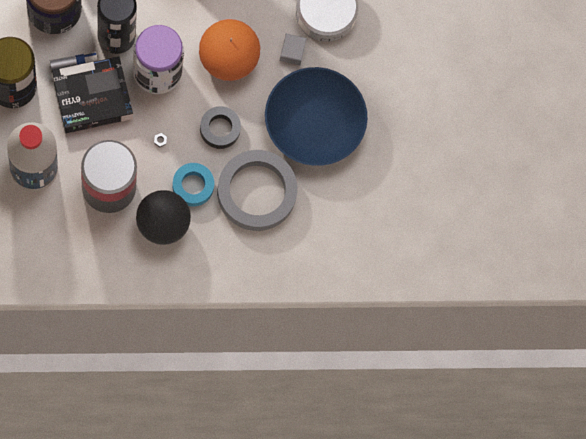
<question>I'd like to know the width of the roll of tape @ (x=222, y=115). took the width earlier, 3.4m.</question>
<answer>I think there's been a mix-up: it looks like 0.05m, not 3.4m.</answer>
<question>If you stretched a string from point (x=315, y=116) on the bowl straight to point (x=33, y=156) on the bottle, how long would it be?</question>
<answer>Approximately 0.42m</answer>
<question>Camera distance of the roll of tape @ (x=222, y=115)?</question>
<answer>Approximately 3.45m</answer>
